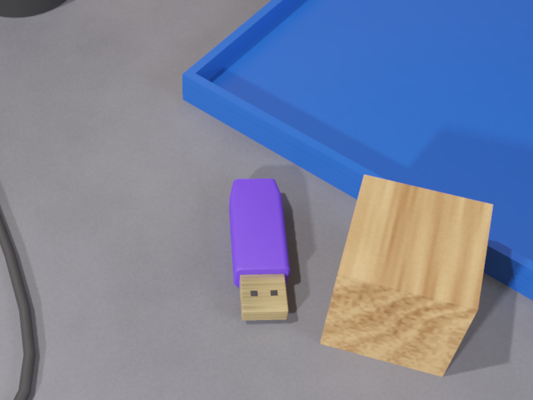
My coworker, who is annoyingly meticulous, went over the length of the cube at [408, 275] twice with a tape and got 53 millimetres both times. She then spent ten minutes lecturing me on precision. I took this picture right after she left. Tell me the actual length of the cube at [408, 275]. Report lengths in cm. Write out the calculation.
Real size = 5.3 cm (given)
Answer: 5.3 cm
